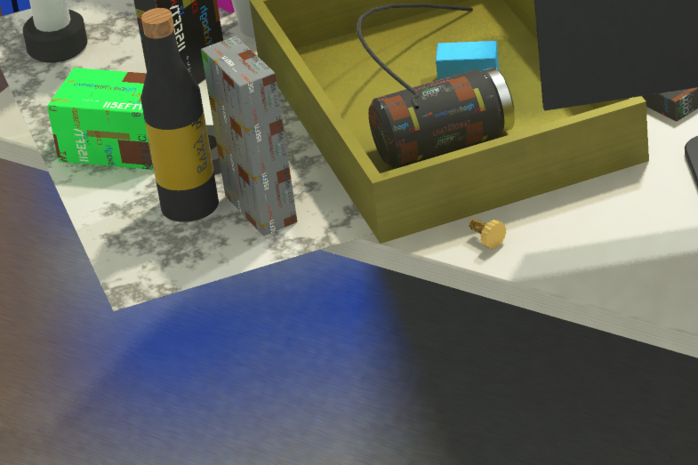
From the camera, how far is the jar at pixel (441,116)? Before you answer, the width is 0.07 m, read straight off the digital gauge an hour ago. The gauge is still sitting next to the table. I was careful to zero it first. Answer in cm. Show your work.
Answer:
True size ≈ 7.0 cm (given)
Edges: (432, 82), (451, 149)
Size in the image = √((451 - 432)² + (149 - 82)²) = 70 px
Focal length ≈ 2570 px
Distance from the camera = focal length × true size / size in the image = 2570 × 7.0 / 70 = 257.0 cm
